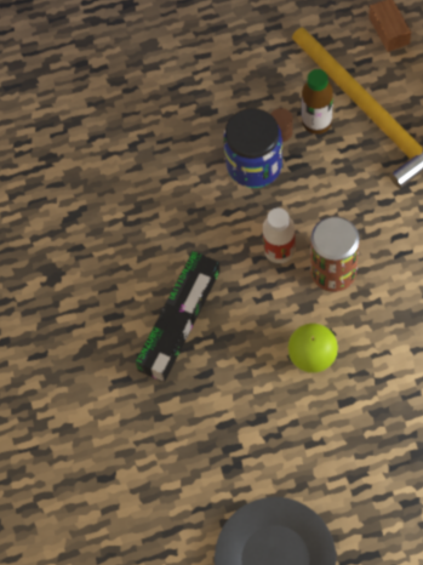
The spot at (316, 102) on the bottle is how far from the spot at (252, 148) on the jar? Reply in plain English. Straight-line distance, the spot at (252, 148) on the jar to the spot at (316, 102) on the bottle: 0.13 m.
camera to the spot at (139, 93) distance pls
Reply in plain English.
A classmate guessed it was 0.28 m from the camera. In camera coordinates, the spot at (139, 93) has a depth of 2.16 m.
